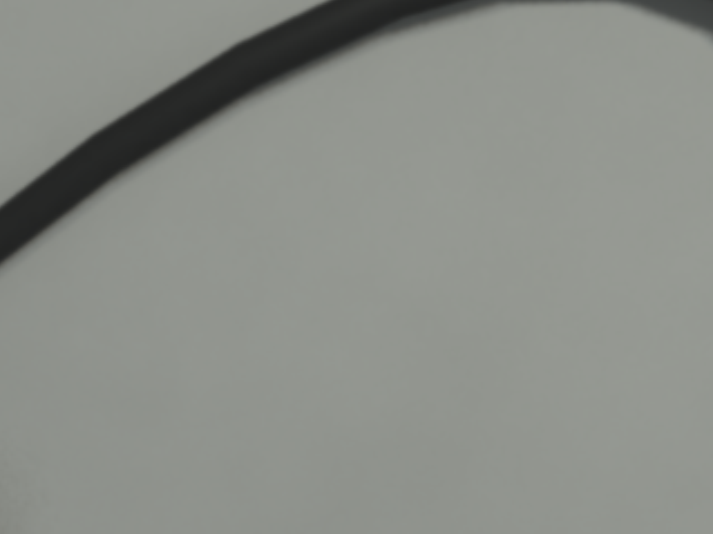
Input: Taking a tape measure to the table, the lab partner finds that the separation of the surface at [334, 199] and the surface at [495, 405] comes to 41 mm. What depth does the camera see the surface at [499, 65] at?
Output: 122 mm
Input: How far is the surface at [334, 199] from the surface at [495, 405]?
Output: 41 mm
